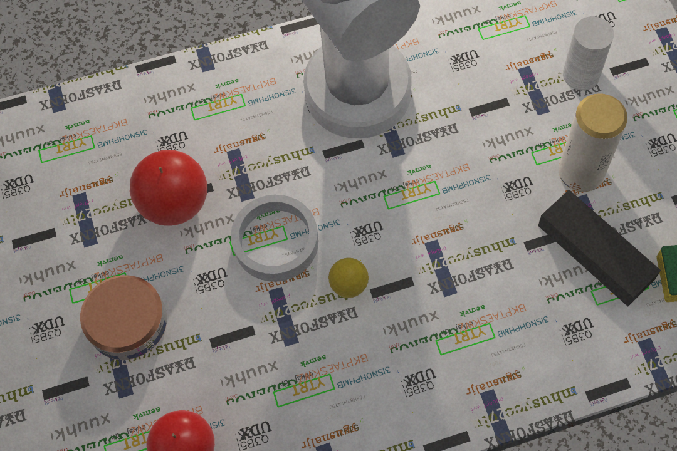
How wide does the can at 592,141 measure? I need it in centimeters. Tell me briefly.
About 5.2 cm.
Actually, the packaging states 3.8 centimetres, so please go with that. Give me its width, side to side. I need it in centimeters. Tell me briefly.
3.8 cm
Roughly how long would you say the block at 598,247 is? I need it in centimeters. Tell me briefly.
9.8 cm.
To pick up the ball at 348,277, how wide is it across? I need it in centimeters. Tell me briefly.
3.1 cm
